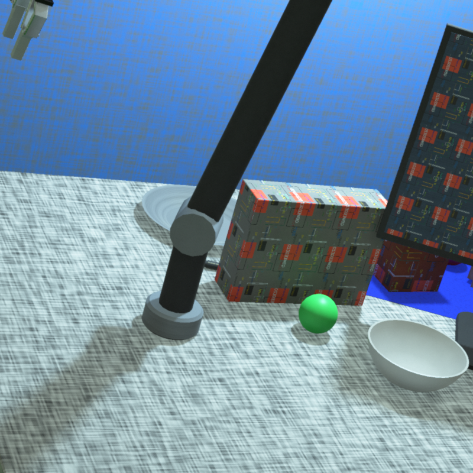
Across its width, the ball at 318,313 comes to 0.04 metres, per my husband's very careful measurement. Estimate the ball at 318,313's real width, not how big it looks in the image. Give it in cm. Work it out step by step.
Physical size = 4.0 cm (as stated)
Answer: 4.0 cm
